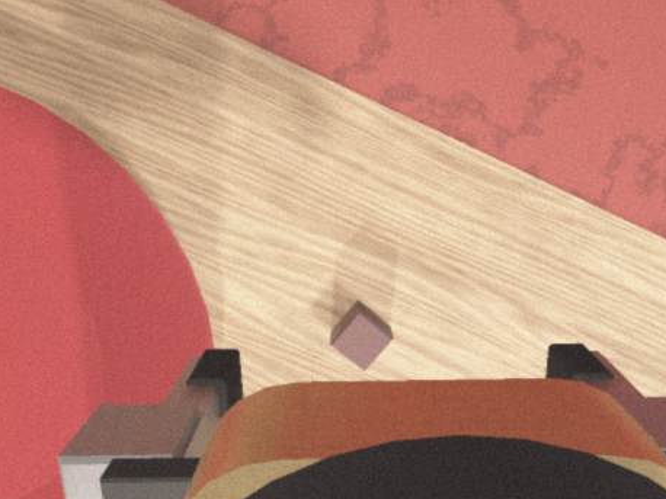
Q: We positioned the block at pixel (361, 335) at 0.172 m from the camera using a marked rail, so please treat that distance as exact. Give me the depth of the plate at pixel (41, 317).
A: 0.186 m
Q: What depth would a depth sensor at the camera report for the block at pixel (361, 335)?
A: 0.172 m
